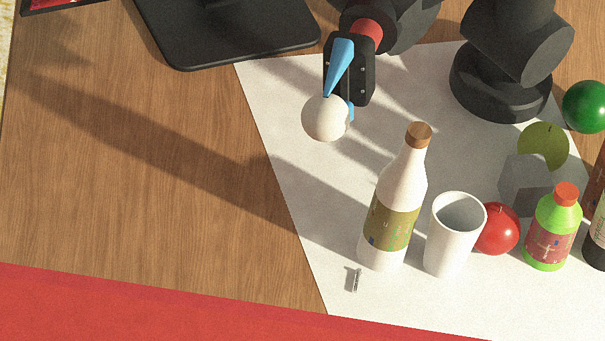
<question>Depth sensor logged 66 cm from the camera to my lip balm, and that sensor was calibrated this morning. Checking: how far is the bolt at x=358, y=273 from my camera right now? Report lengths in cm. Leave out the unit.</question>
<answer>487</answer>
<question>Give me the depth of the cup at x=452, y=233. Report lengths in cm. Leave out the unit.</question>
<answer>482</answer>
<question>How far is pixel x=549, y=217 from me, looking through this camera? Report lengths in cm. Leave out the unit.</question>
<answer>487</answer>
